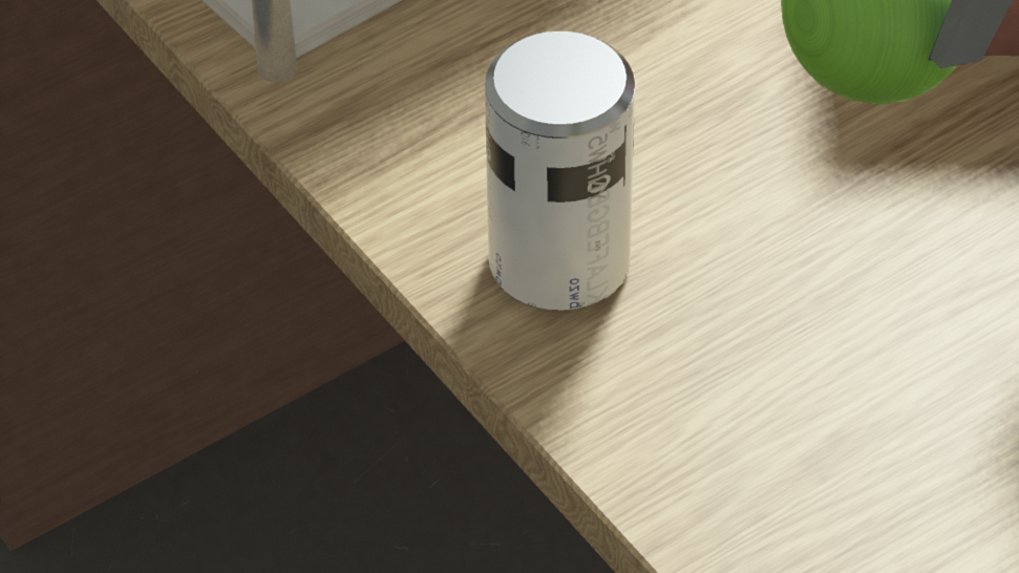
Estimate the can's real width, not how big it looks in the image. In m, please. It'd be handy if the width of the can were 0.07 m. Approx. 0.06 m.
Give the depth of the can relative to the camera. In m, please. Approx. 1.4 m.
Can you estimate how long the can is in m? Approx. 0.13 m.
